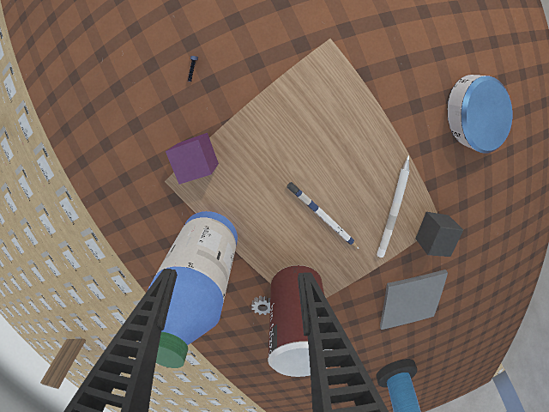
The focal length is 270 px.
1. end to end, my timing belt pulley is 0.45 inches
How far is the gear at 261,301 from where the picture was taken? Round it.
14 inches.
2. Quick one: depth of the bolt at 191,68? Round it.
9 inches.
